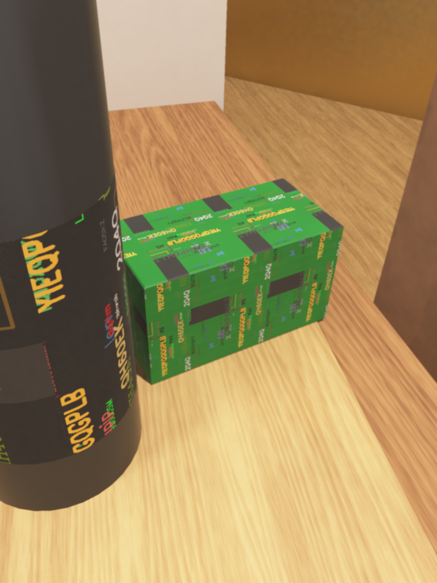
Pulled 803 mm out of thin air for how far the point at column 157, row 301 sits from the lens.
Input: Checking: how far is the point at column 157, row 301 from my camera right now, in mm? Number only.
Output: 287
